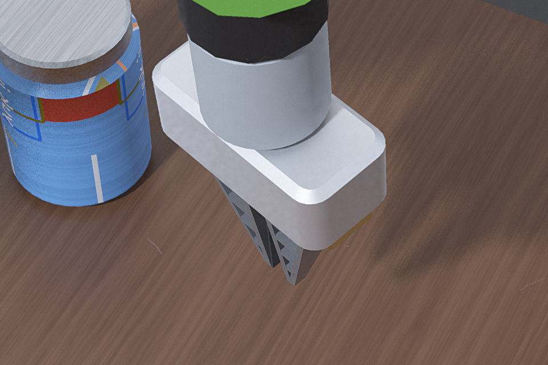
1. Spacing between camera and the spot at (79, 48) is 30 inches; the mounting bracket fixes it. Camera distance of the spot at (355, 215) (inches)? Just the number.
24.7
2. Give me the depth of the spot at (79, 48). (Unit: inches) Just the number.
30
